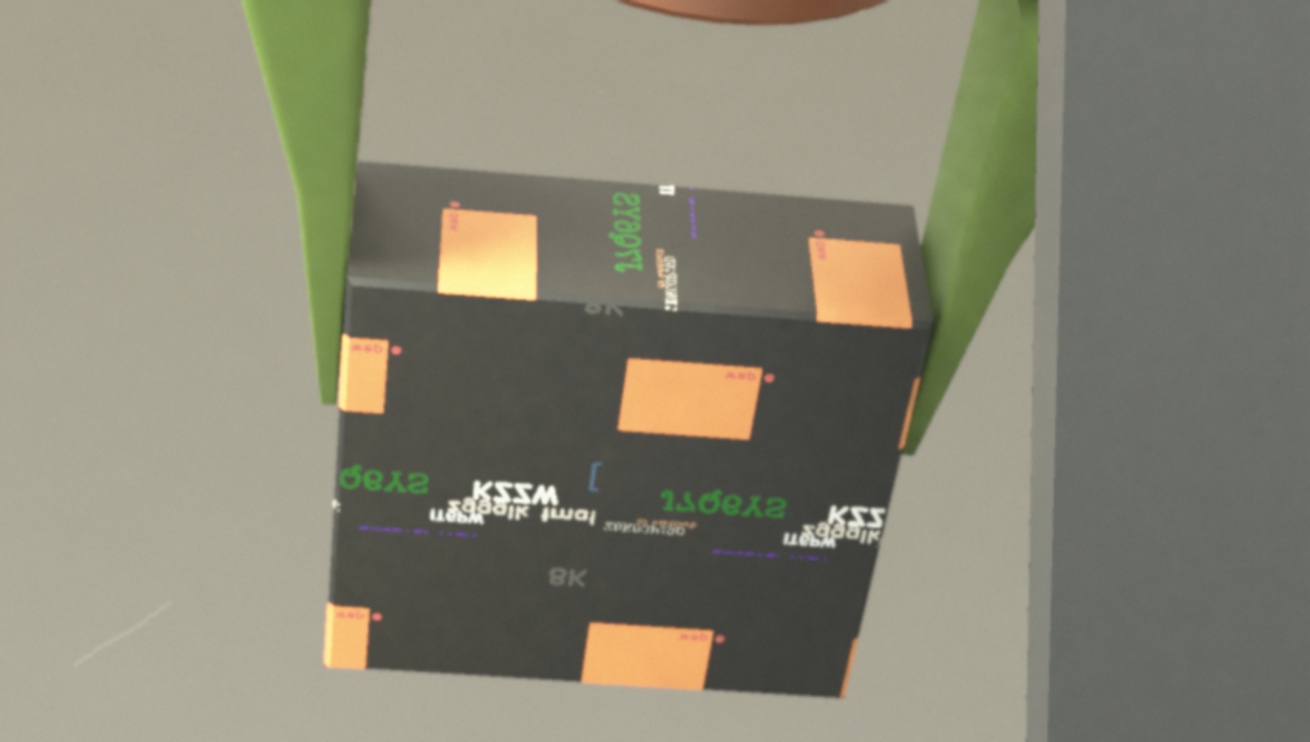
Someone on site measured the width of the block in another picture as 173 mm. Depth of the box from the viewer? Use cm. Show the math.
Real span ≈ 7.9 cm
Edge pixels: (338, 413), (902, 448)
Span in the image = √((902 − 338)² + (448 − 413)²) = 565 px
Focal length ≈ 2680 px
Depth = focal length × real span ÷ span in the image = 2680 × 7.9 ÷ 565 = 37.5 cm
